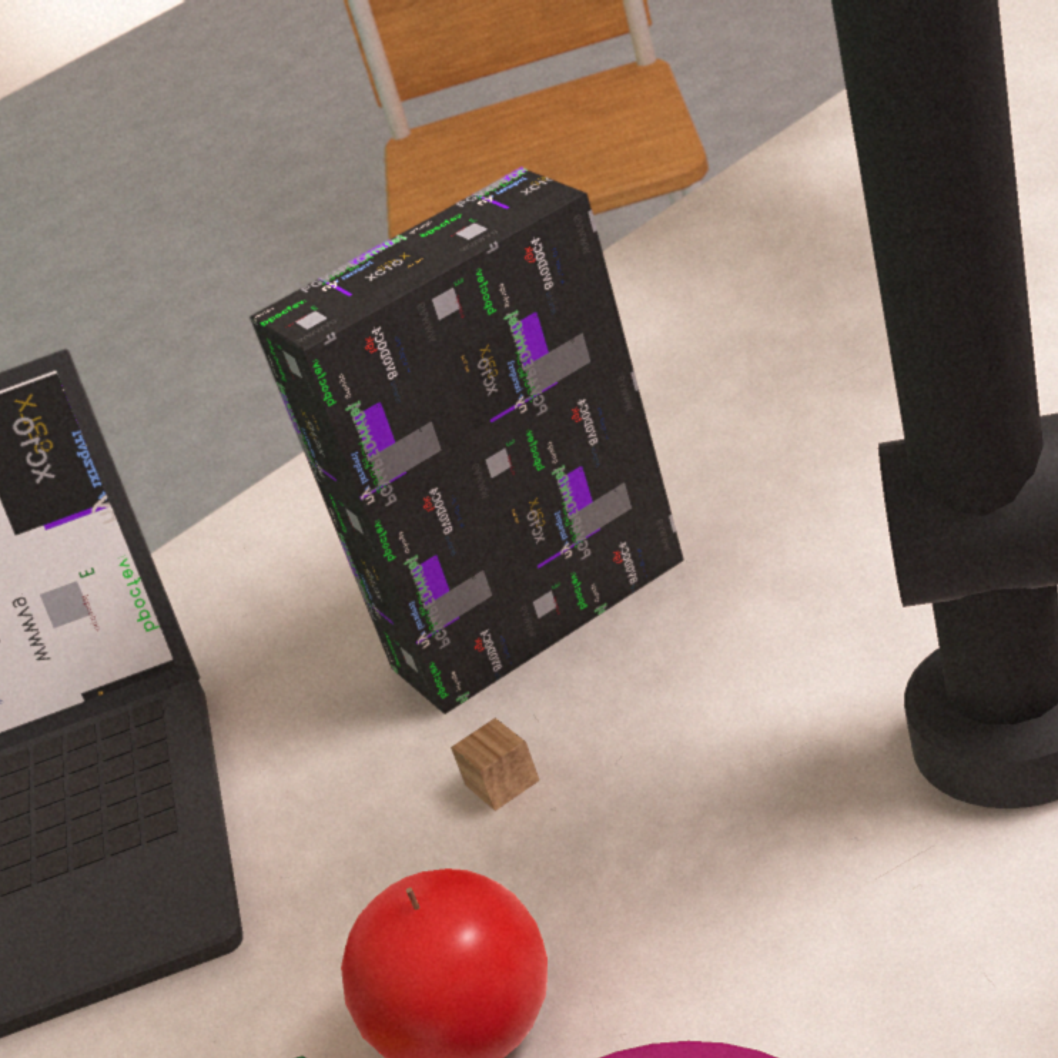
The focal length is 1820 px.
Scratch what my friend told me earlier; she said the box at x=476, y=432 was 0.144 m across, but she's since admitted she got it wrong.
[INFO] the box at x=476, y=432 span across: 0.165 m
